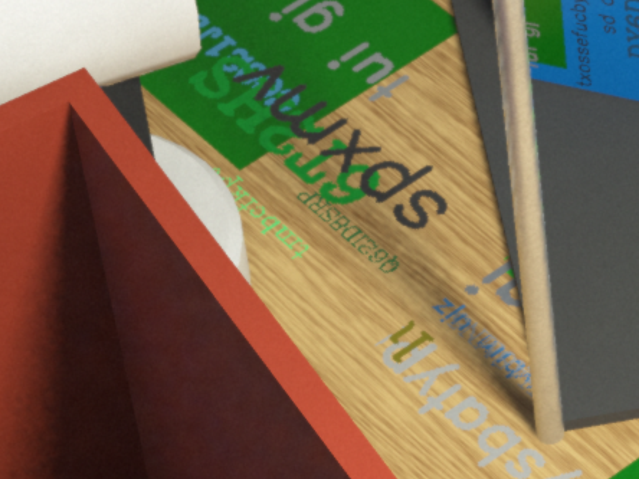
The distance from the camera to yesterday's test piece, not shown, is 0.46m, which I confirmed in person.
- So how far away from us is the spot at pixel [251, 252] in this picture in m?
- about 1.43m
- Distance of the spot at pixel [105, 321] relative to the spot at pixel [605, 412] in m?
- about 0.2m
